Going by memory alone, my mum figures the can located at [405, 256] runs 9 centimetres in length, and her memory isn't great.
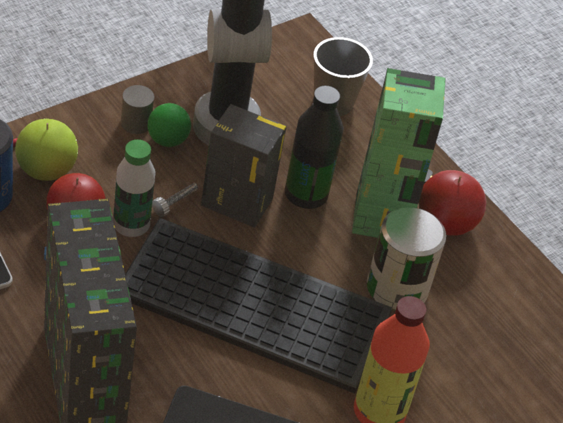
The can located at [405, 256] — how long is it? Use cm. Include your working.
Depth ≈ 180.2 cm
Endpoints: (390, 306), (420, 210)
Span in pixels = sqrt((420 - 390)^2 + (306 - 210)^2) = 101 px
Focal length ≈ 1540 px
Real span = depth * span in pixels / focal length = 180.2 * 101 / 1540 = 11.8 cm
